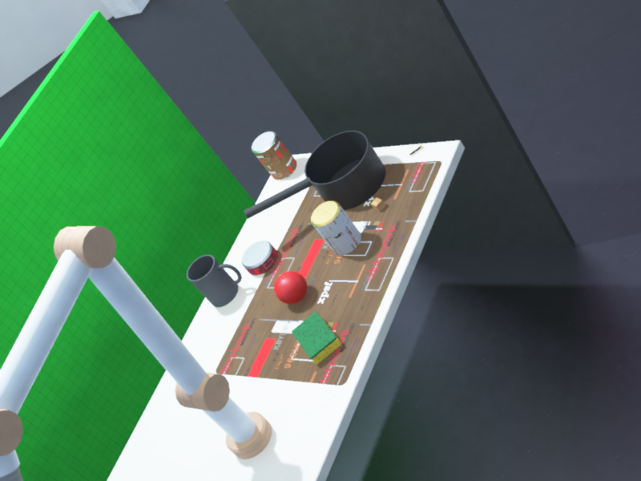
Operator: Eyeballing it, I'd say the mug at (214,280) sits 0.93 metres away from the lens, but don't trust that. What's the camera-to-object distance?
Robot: Roughly 2.38 metres
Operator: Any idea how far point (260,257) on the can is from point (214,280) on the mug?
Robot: Roughly 0.12 metres
